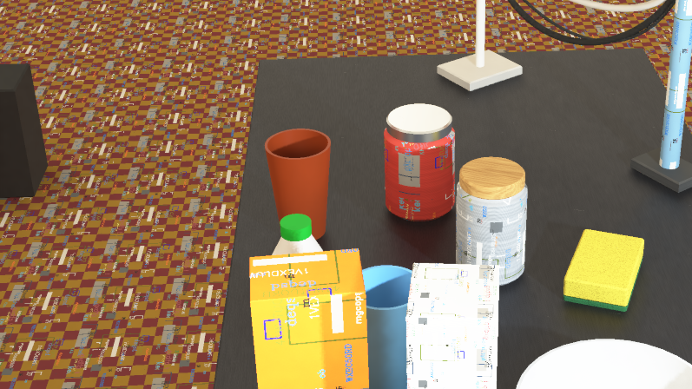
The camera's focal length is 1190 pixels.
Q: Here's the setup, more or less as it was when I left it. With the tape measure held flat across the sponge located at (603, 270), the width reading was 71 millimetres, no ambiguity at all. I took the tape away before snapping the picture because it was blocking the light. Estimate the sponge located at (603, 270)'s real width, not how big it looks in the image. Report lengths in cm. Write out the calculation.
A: True size ≈ 7.1 cm (given)
Answer: 7.1 cm
